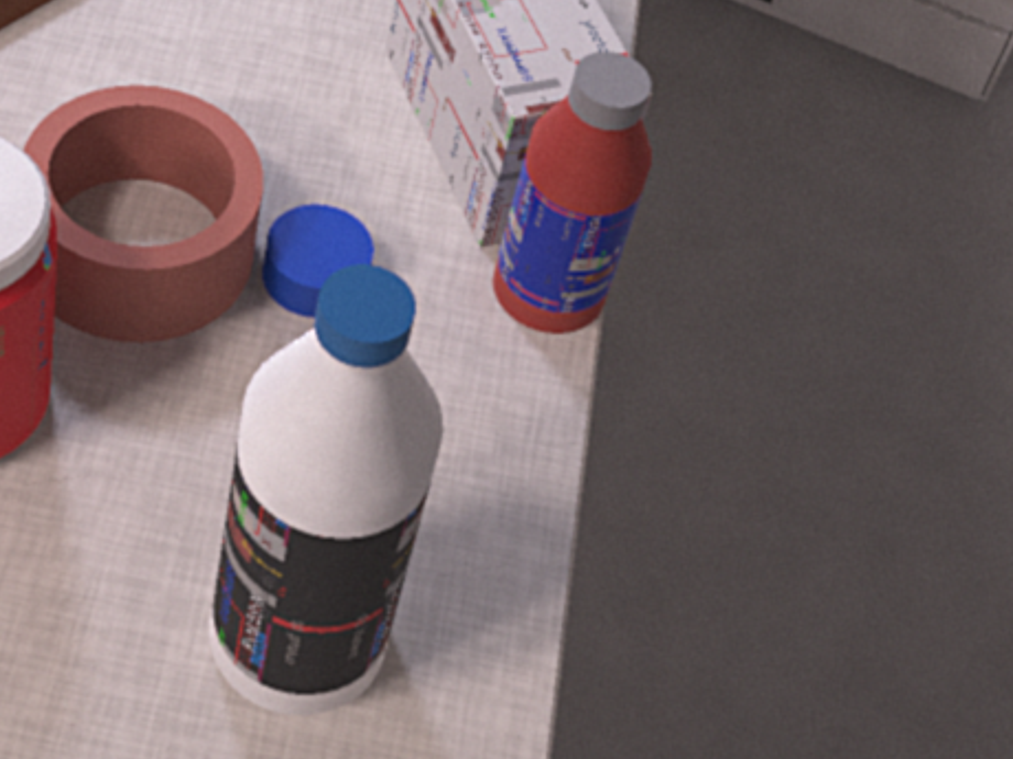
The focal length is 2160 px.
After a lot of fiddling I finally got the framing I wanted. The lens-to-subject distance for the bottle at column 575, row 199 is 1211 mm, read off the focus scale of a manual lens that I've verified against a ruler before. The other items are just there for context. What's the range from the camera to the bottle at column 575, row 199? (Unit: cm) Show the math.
Depth ~ 121.1 cm, as given
No estimate is needed, so the answer is 121.1 cm.
